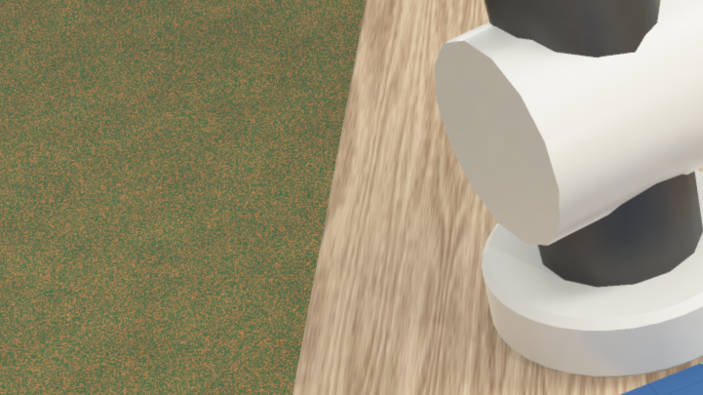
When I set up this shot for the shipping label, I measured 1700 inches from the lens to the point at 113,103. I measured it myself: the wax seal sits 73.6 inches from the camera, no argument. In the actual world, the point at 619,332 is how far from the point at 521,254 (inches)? 3.1 inches or so.
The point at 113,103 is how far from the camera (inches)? It looks closer to 109.6 inches, so I'd double-check that 1700 inches.
